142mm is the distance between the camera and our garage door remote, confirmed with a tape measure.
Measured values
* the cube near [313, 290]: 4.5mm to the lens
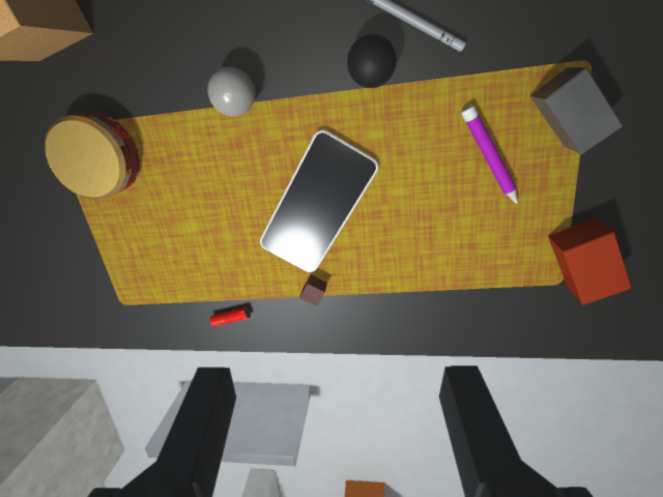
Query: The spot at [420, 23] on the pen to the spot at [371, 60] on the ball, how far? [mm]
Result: Around 60mm.
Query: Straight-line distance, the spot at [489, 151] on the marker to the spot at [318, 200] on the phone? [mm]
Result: Around 172mm.
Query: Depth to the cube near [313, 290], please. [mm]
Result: About 444mm, going by the photo. Is 4.5mm a typo?
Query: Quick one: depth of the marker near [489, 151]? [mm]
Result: Around 369mm.
